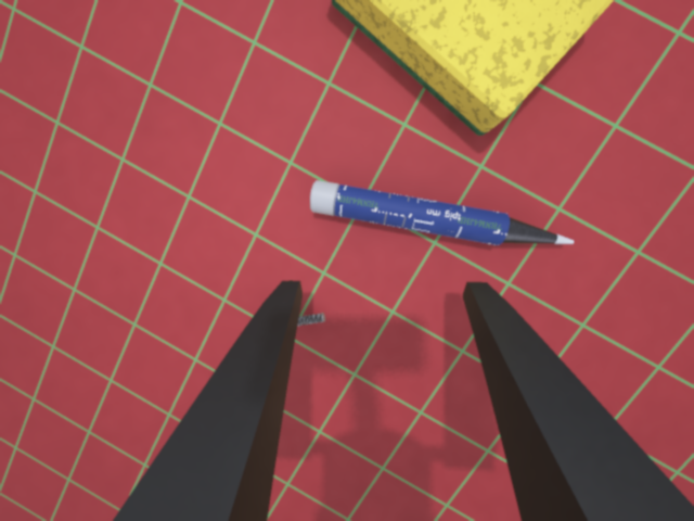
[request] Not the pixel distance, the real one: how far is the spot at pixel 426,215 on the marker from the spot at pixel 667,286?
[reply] 14.4 cm
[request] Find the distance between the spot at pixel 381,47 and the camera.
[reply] 16.1 cm
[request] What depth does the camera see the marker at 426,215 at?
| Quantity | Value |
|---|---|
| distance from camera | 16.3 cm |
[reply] 16.3 cm
